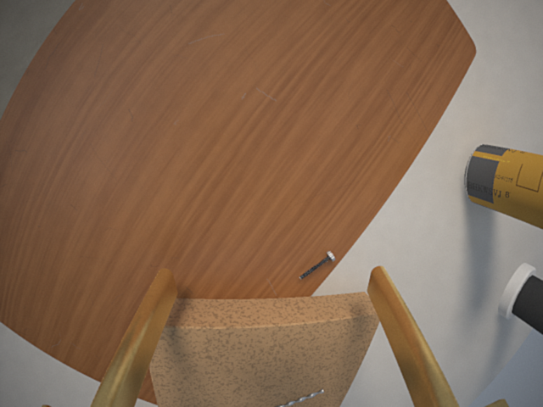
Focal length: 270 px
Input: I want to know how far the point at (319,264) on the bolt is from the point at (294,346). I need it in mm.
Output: ~53 millimetres
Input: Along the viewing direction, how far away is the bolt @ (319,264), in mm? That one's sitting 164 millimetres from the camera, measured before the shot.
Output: 164 millimetres
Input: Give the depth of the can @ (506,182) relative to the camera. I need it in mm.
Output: ~145 millimetres
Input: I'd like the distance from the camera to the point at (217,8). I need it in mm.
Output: ~114 millimetres
